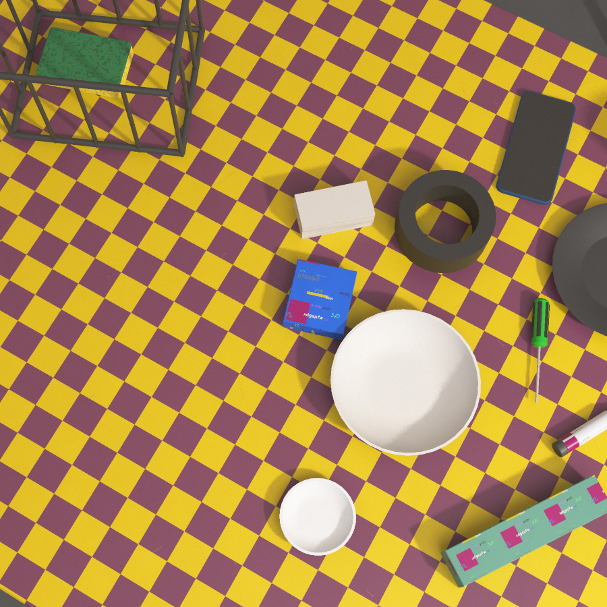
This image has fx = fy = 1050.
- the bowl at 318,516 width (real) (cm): 8.5
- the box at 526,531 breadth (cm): 4.2
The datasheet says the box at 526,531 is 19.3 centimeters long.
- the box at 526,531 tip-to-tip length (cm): 19.3
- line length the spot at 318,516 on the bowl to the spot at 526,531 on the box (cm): 22.9
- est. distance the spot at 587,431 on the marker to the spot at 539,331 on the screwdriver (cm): 12.7
